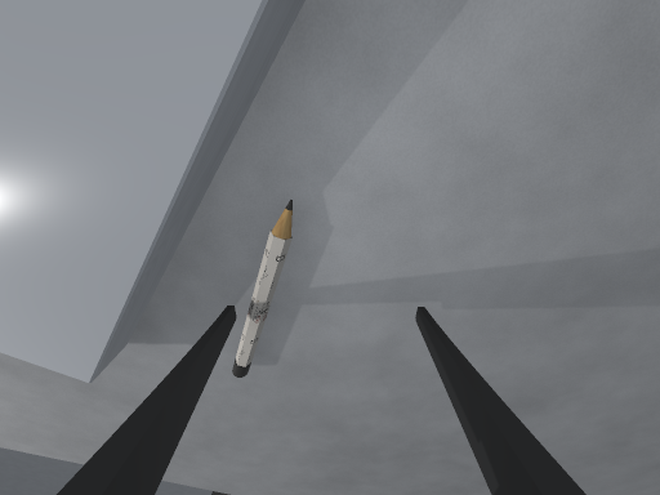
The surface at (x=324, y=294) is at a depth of 126 mm.
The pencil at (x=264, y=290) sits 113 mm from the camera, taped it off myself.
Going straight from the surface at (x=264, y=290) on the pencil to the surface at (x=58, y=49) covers 96 mm.
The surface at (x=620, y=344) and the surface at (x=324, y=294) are 187 mm apart.
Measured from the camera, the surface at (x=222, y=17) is 54 mm away.
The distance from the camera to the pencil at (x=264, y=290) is 113 mm.
